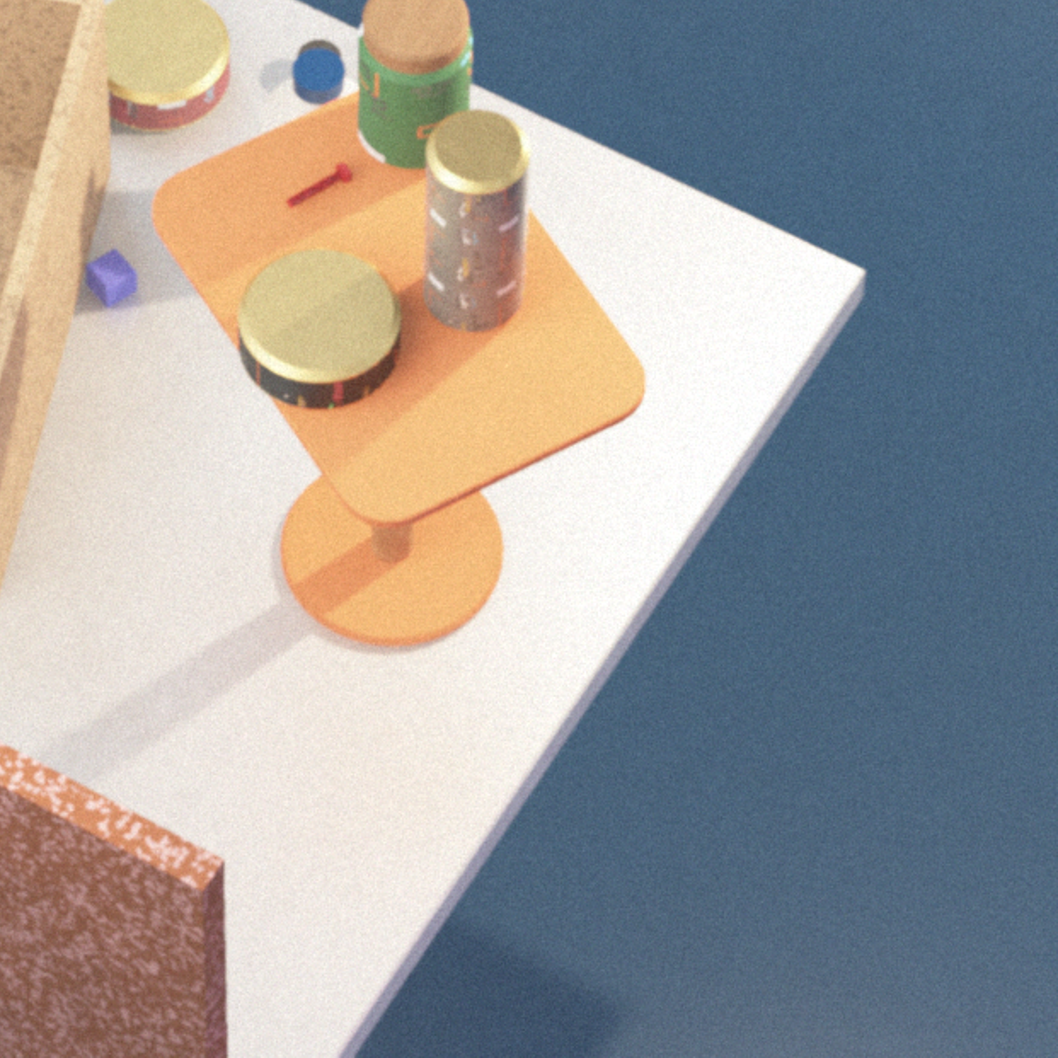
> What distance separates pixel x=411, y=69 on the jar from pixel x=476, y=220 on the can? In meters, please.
About 0.11m apart.
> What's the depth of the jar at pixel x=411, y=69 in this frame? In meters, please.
I'd estimate 3.45m.
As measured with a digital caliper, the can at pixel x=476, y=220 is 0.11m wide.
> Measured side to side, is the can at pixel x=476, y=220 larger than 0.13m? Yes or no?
No.
